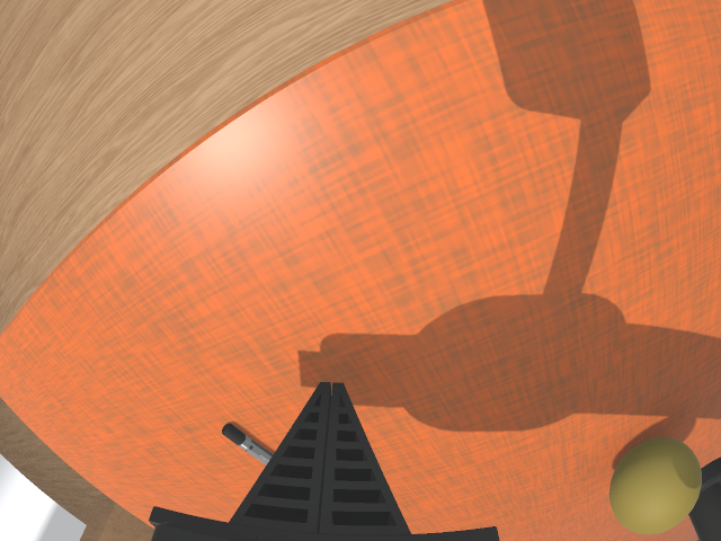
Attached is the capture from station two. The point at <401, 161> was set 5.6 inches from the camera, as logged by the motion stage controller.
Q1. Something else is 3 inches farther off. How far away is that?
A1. 8.6 inches

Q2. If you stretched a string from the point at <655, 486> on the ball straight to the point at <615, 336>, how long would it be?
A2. 5.6 inches

